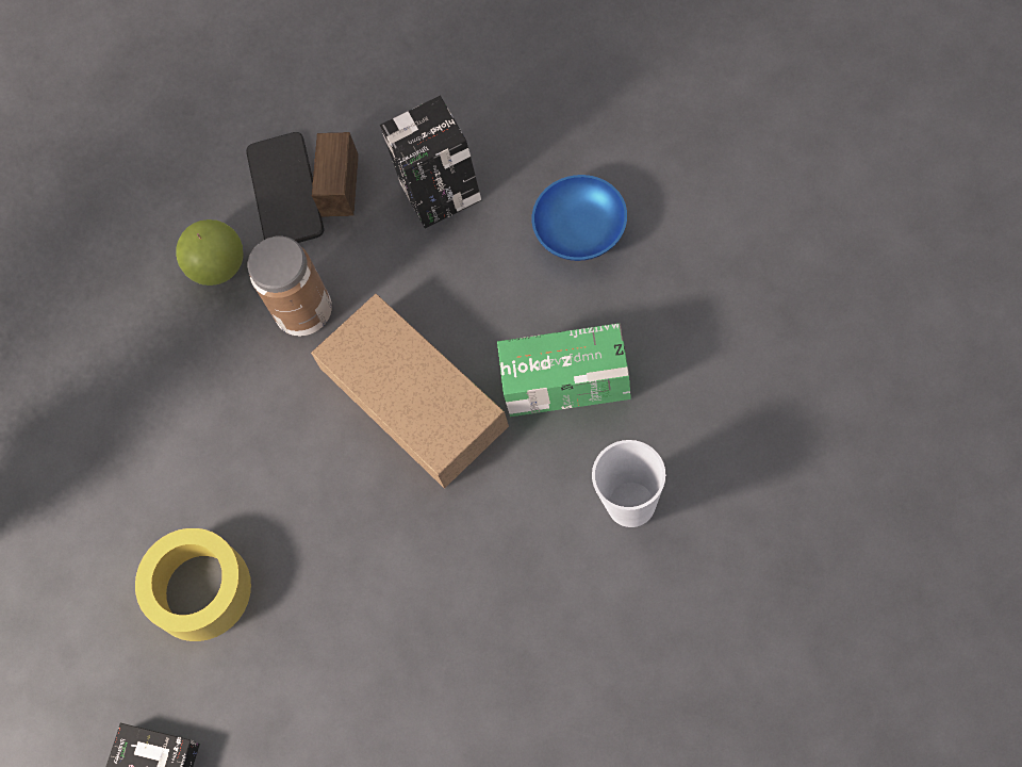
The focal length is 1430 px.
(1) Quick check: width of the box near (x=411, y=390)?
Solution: 0.1 metres
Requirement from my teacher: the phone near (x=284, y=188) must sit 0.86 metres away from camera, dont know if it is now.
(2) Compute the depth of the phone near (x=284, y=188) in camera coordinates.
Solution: 1.71 metres
